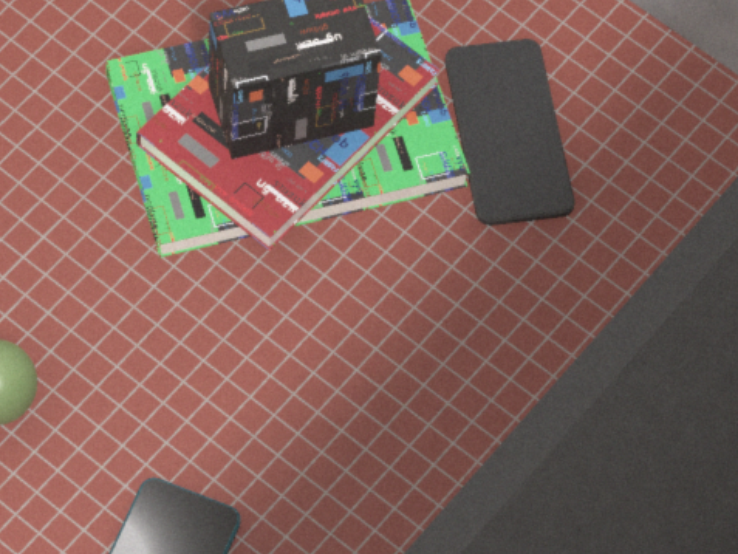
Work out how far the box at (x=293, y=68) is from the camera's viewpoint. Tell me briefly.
6.6 feet, roughly.

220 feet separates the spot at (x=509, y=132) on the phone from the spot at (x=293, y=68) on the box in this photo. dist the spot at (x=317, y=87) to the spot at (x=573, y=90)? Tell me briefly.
Around 0.7 feet.

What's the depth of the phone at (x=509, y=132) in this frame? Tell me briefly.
7.1 feet.

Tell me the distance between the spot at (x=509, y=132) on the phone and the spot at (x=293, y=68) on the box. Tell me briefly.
It looks closer to 0.7 feet, so I'd double-check that 220 feet.

